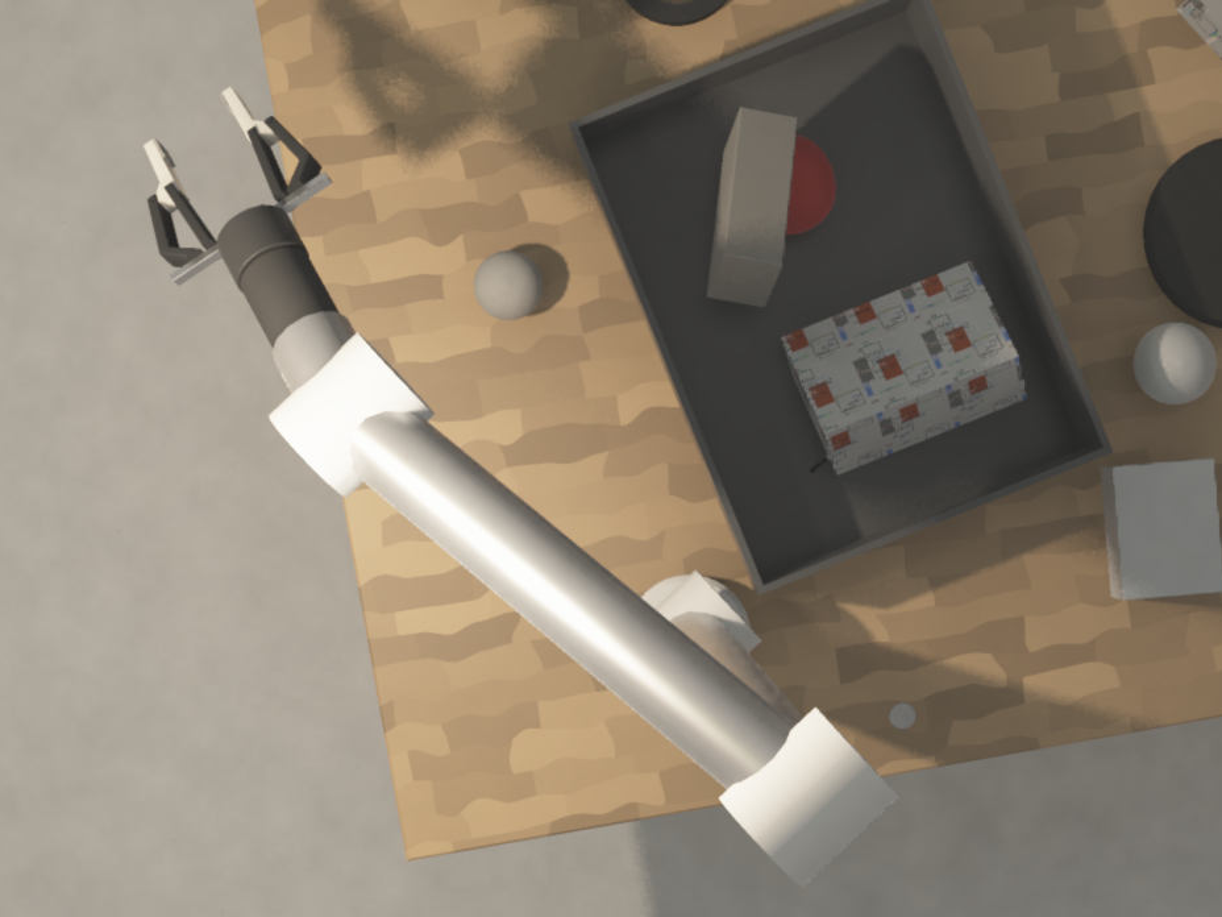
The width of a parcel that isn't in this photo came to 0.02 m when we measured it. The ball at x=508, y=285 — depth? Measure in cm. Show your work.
True size ≈ 5.5 cm
Edges: (484, 309), (533, 261)
Size in the image = √((533 − 484)² + (309 − 261)²) = 69 px
Focal length ≈ 3180 px
Depth = focal length × true size ÷ size in the image = 3180 × 5.5 ÷ 69 = 253.5 cm
